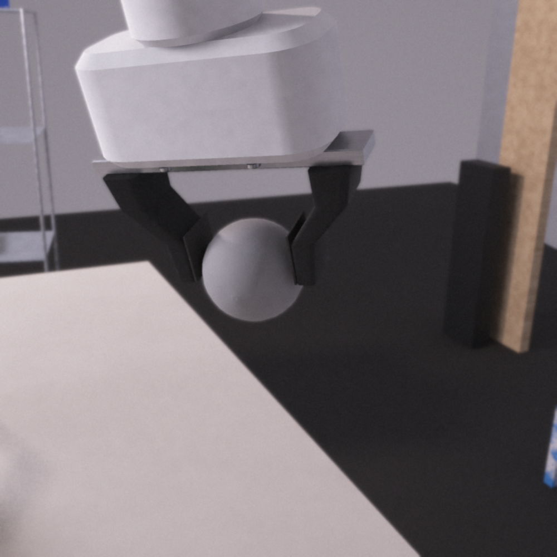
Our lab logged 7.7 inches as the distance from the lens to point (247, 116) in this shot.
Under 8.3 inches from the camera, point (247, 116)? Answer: yep
